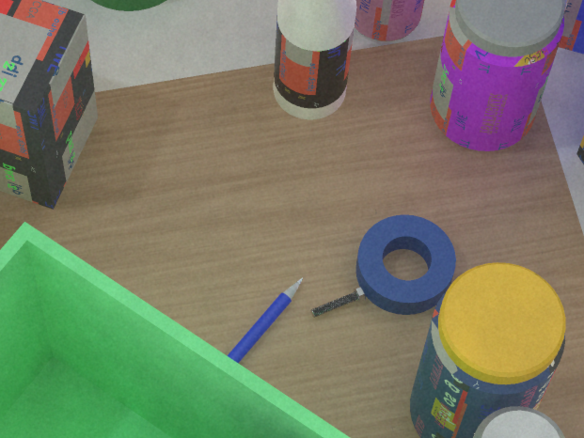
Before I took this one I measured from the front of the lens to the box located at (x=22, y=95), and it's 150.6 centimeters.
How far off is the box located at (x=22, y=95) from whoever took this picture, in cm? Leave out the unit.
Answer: 150.6
